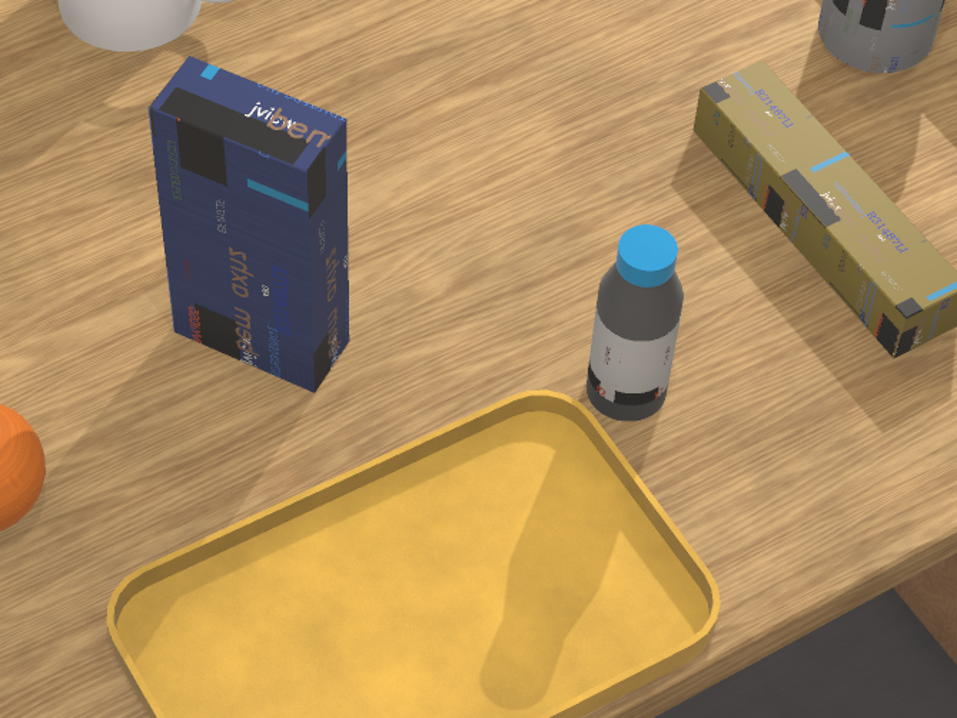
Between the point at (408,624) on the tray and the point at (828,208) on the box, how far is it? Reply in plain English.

From the point at (828,208) on the box to the point at (408,624) on the tray it is 0.343m.

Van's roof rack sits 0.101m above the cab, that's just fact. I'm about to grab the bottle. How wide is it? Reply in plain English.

The width across the bottle works out to 0.043m.

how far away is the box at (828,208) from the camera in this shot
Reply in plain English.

The box at (828,208) is at a depth of 1.305m.

